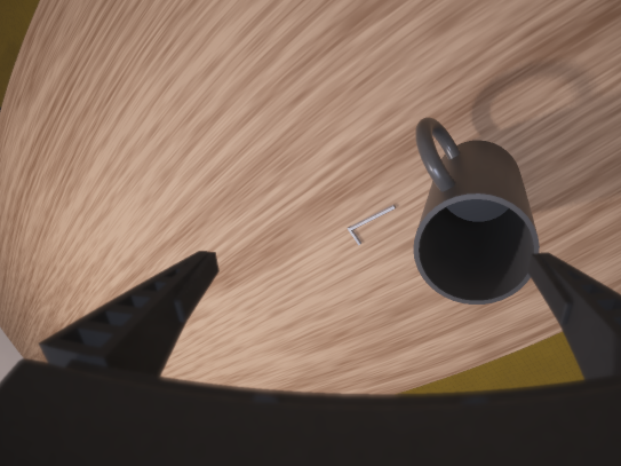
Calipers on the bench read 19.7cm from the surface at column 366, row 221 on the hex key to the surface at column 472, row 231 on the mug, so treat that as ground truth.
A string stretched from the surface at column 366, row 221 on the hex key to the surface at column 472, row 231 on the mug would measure 19.7cm.
